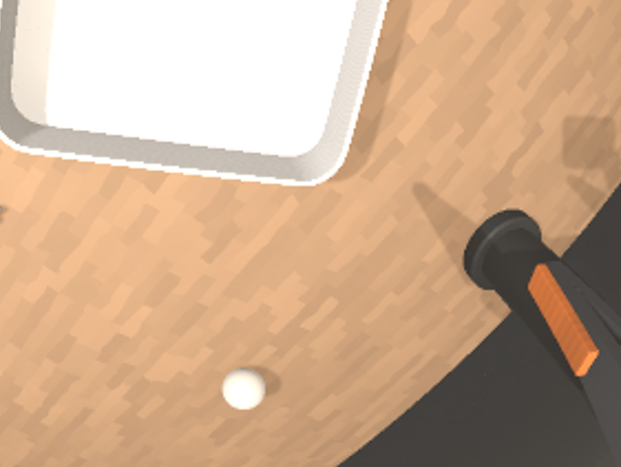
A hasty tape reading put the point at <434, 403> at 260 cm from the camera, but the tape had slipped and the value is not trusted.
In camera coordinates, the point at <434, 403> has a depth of 222 cm.
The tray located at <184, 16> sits 32 cm from the camera.
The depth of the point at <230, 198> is 41 cm.
